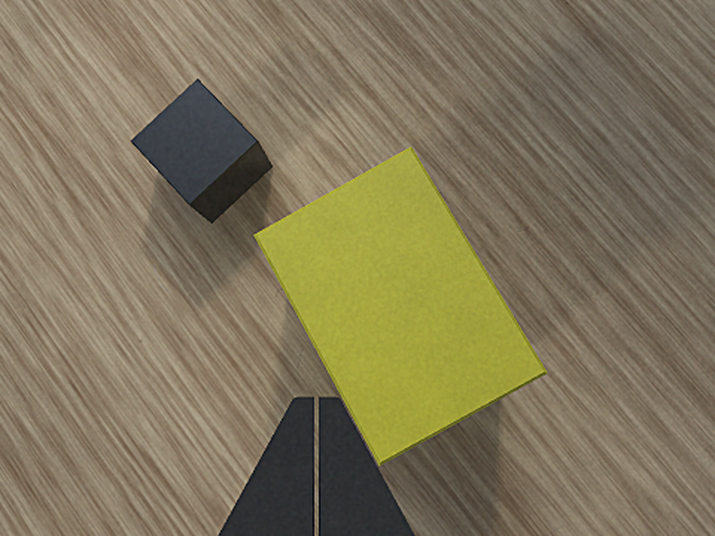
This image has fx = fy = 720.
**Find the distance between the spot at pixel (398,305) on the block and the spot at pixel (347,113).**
Roughly 86 mm.

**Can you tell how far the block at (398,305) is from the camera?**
Roughly 147 mm.

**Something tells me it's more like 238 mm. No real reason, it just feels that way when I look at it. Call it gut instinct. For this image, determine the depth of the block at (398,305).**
Roughly 147 mm.

